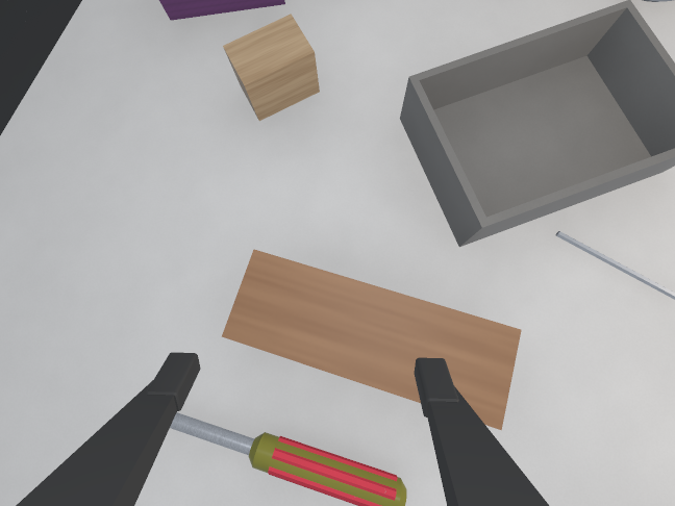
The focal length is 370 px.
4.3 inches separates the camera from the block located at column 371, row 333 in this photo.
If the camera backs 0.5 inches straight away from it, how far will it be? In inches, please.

4.8 inches

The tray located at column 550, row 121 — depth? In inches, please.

5.9 inches

